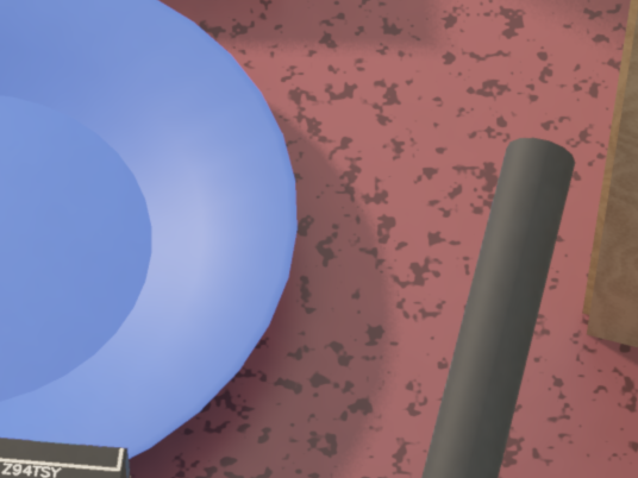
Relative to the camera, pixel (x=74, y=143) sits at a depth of 1.005 m.
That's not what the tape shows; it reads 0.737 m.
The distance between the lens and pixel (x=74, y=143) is 0.737 m.
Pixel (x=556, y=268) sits 0.718 m from the camera.
